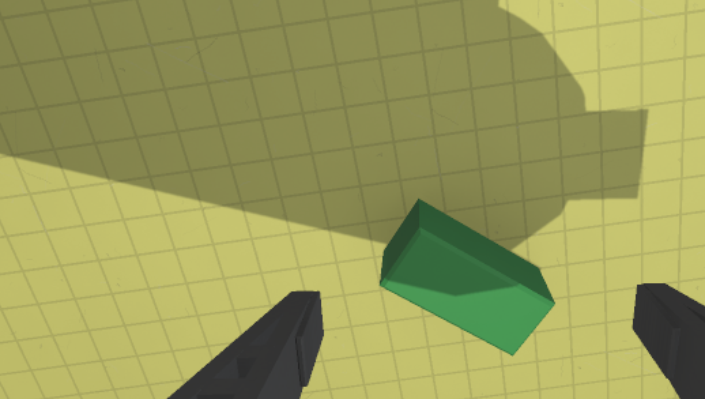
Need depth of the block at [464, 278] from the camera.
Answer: About 175mm
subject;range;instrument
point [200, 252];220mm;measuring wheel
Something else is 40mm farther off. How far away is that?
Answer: 260mm
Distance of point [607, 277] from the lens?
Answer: About 204mm
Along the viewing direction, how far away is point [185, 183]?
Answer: About 209mm
